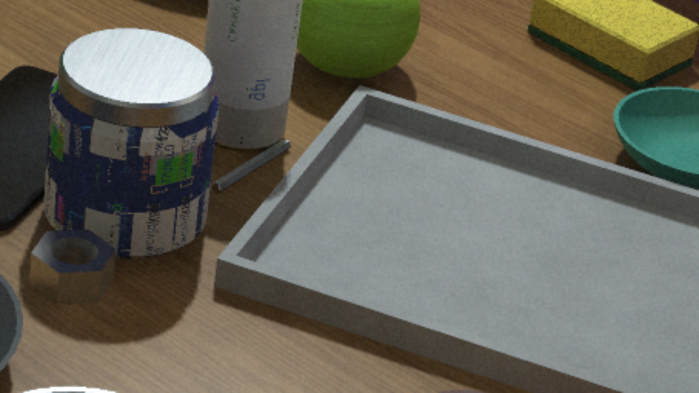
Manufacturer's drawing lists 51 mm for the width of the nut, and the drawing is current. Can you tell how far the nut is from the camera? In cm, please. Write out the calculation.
Actual size = 5.1 cm (from the question)
Opposite edges: (31, 267), (113, 267)
Size in pixels = 113 - 31 = 82 px
Focal length ≈ 2170 px
Depth = focal length · actual size / size in pixels = 2170 · 5.1 / 82 = 135.0 cm
